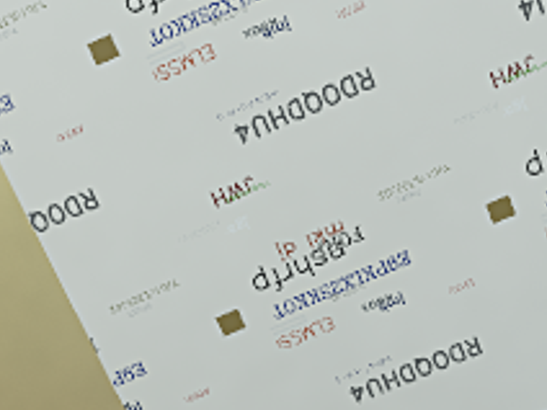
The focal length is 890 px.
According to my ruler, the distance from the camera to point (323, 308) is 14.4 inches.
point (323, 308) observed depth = 14.4 inches
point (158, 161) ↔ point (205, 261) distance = 1.8 inches
